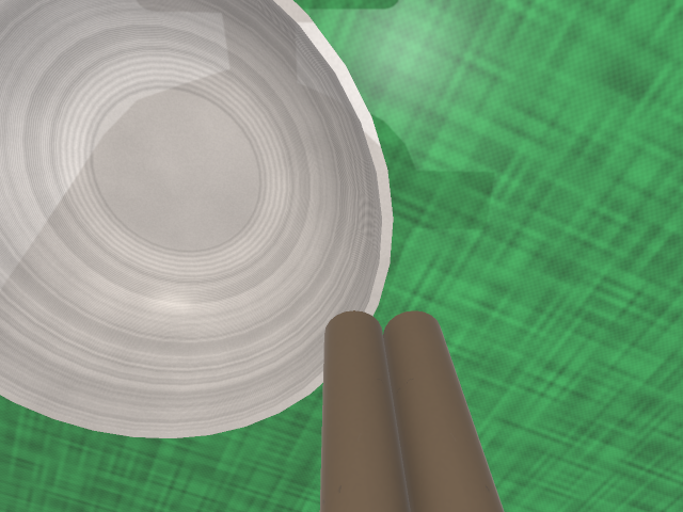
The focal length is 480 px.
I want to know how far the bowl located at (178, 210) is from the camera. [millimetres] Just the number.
192

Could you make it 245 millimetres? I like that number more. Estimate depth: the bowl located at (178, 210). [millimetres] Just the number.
192

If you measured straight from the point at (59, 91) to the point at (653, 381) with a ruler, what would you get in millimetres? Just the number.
280

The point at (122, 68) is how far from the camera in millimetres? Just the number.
168

